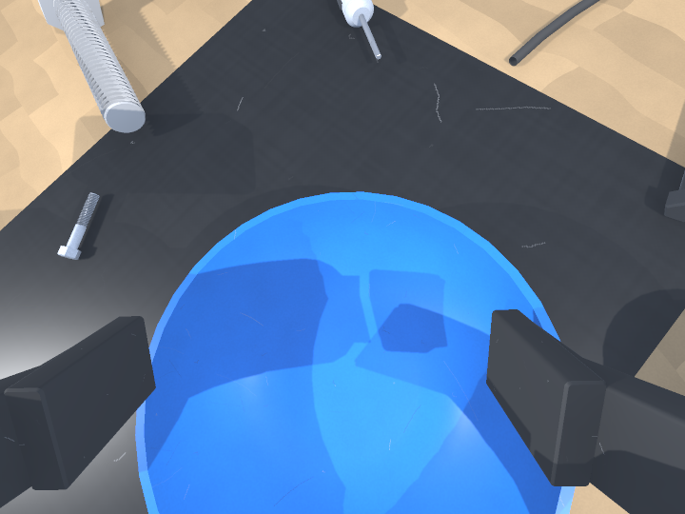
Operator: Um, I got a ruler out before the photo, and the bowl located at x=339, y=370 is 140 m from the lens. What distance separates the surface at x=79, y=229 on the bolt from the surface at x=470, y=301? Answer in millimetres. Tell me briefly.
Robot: They're about 192 mm apart.
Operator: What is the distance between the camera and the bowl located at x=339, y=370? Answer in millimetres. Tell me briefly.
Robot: 140 m can't be right. It looks like about 142 mm.
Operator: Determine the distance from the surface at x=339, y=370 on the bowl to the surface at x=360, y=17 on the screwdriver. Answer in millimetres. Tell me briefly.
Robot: About 181 mm.
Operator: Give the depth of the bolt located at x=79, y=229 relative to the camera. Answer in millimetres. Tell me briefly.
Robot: The bolt located at x=79, y=229 sits about 180 mm away.
